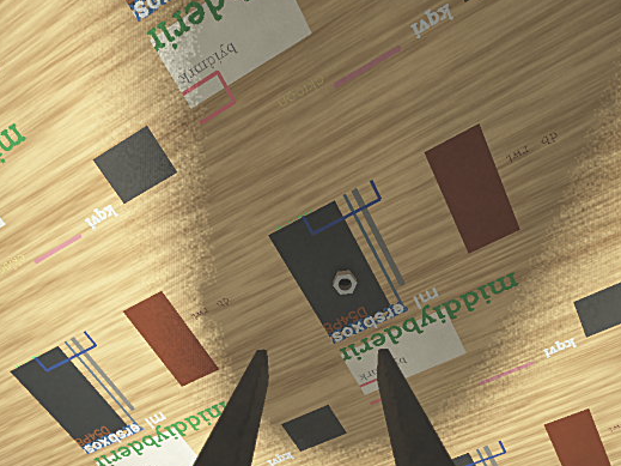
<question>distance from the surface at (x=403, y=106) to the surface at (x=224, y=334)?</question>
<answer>I'd say 0.181 meters.</answer>
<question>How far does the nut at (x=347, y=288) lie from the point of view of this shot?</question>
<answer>Depth: 0.217 meters.</answer>
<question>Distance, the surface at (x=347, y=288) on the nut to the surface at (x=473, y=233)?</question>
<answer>About 0.083 meters, straight-line.</answer>
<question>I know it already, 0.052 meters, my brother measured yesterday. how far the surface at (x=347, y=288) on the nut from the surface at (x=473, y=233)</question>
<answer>It's 0.052 meters, as stated.</answer>
